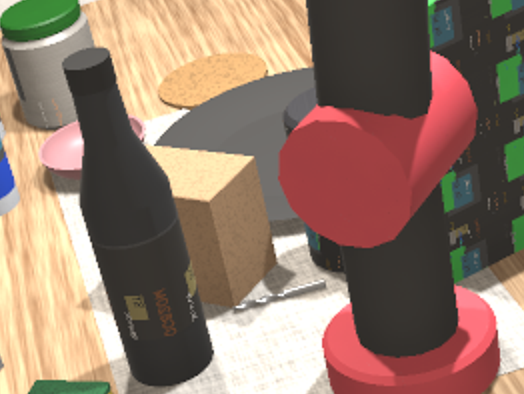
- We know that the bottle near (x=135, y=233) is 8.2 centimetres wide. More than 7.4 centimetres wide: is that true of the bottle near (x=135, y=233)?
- Yes.
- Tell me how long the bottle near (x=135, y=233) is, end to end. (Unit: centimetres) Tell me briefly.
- 32.7 centimetres.
